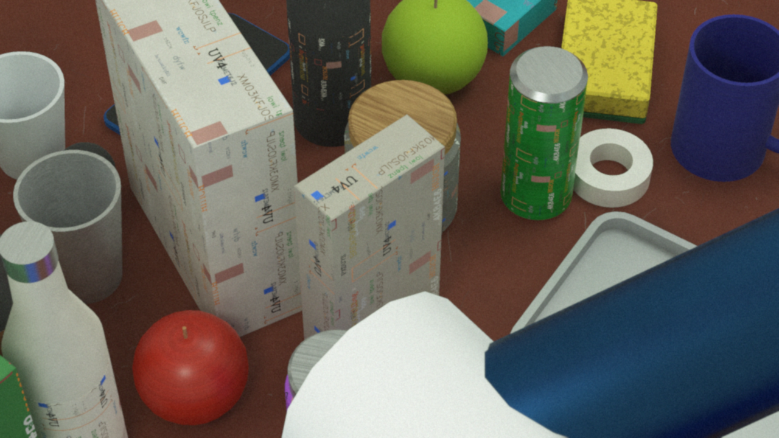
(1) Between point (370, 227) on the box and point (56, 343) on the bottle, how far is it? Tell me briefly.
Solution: ~0.206 m
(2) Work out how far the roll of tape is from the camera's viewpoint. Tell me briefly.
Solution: 1.215 m from the camera.
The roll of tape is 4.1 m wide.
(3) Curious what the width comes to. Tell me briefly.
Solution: 4.1 m can't be right. It looks like about 0.055 m.
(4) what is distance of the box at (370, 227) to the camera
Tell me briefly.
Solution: The depth is 1.03 m.
